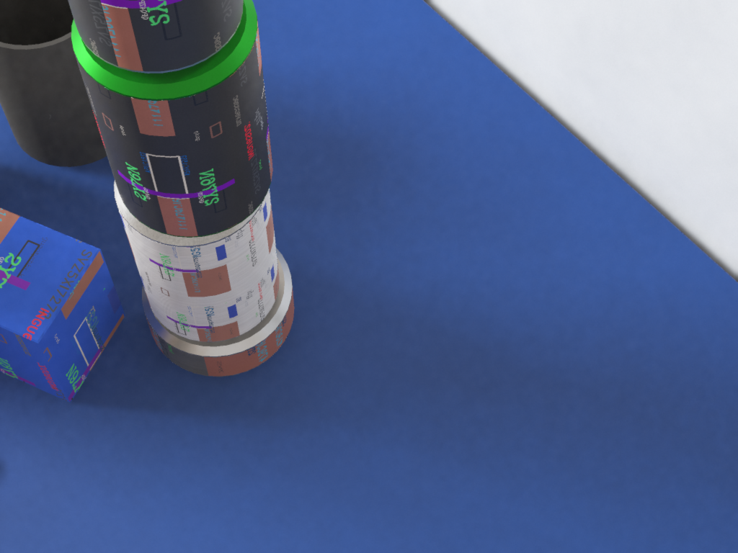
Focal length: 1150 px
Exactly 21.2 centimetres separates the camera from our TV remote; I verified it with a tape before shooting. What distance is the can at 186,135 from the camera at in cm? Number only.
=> 46.2
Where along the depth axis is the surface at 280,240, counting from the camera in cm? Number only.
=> 70.4
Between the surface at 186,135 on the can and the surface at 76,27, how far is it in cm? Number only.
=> 5.9
